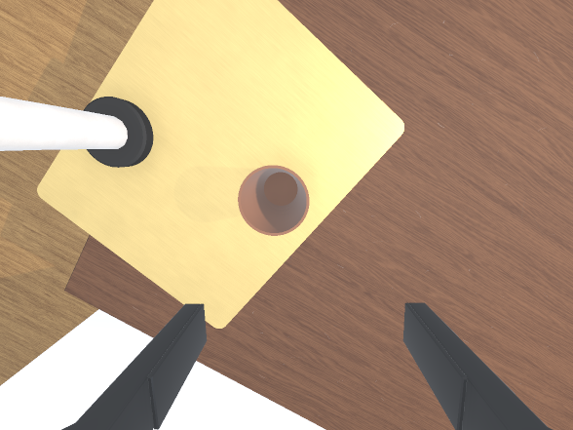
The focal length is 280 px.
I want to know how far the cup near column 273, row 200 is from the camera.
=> It's about 0.391 m away.
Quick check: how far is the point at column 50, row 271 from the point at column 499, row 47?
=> Straight line: 1.771 m.
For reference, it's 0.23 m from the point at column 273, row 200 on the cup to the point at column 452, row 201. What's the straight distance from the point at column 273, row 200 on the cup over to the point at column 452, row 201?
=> I get 0.23 m.
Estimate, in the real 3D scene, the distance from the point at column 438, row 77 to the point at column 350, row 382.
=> Straight line: 0.436 m.
